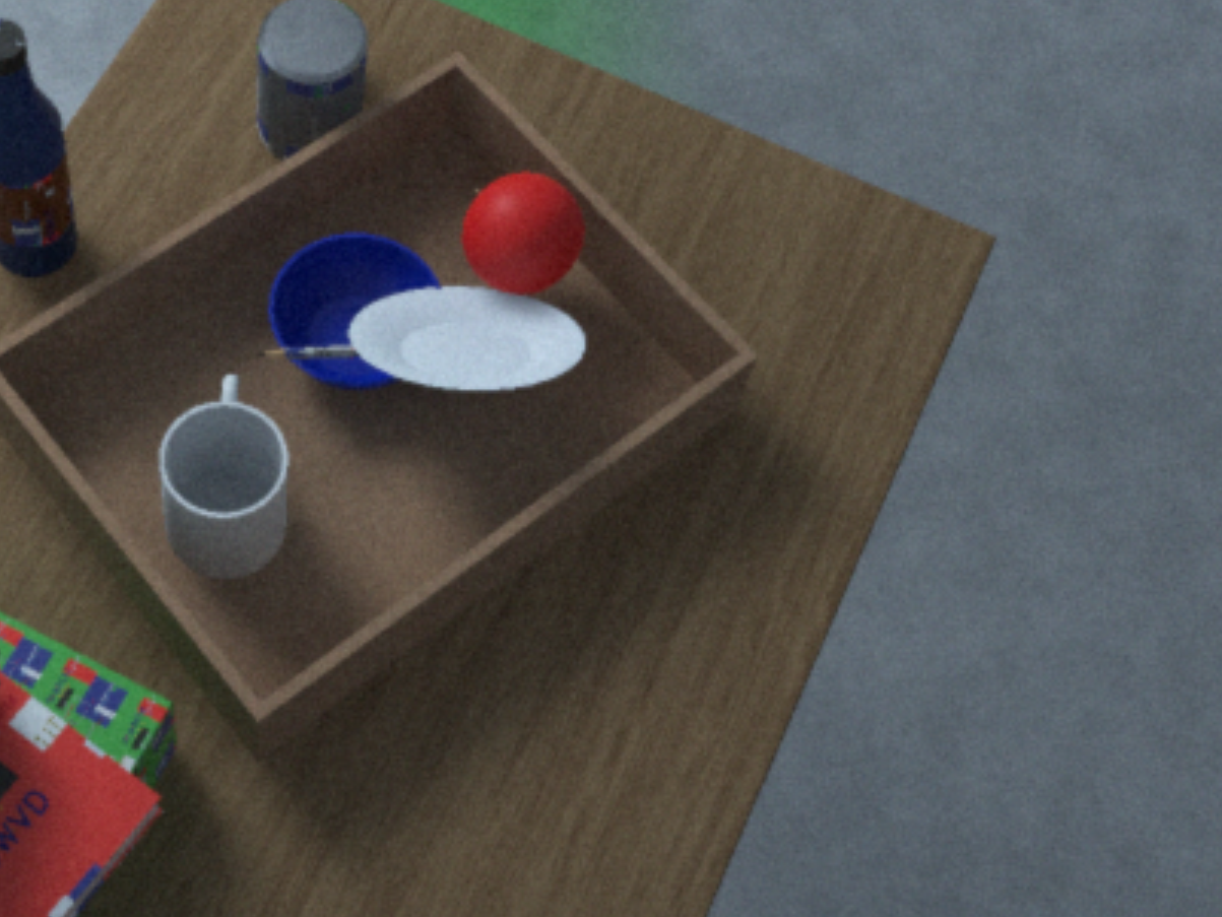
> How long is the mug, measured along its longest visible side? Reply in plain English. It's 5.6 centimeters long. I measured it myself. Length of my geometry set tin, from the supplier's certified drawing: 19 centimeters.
It's 5.6 centimeters long.
